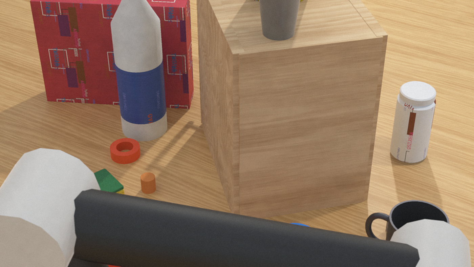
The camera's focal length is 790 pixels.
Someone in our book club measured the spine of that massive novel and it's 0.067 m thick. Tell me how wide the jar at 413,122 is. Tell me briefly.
About 0.07 m.
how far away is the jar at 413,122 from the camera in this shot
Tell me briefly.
Approximately 1.4 m.
